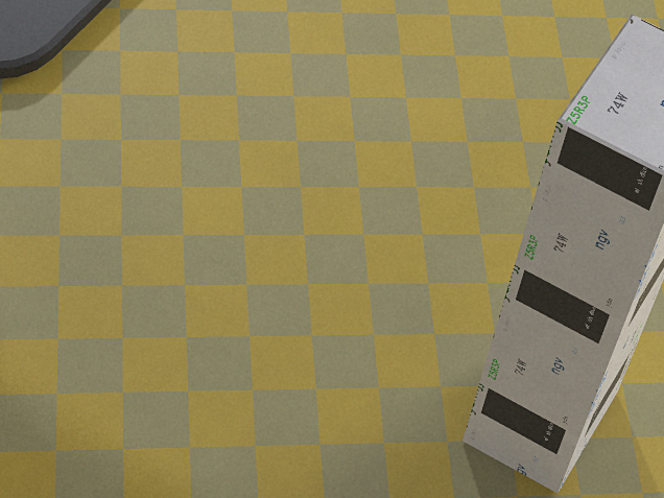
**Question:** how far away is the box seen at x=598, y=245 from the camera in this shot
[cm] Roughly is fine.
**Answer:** About 55cm

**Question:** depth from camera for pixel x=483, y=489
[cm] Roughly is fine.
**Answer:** About 66cm

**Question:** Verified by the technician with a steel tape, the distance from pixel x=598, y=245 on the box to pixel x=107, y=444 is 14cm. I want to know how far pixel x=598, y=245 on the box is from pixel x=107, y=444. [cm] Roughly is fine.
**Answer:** 14cm

